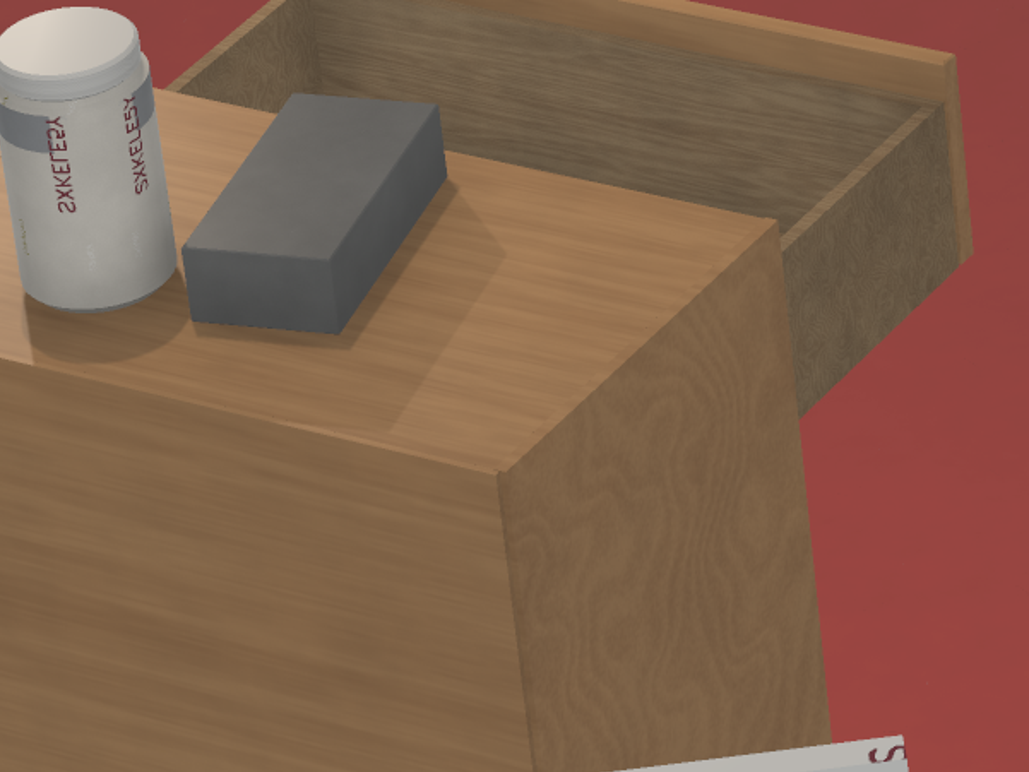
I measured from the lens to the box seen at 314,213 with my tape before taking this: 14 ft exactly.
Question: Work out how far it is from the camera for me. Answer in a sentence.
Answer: The distance from the camera to the box seen at 314,213 is 14 ft.

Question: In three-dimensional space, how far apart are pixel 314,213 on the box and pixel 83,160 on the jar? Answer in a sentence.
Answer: The vector from pixel 314,213 on the box to pixel 83,160 on the jar has a length of 0.4 ft.

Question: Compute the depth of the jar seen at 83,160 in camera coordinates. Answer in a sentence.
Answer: The jar seen at 83,160 has a depth from the camera of 13.9 ft.

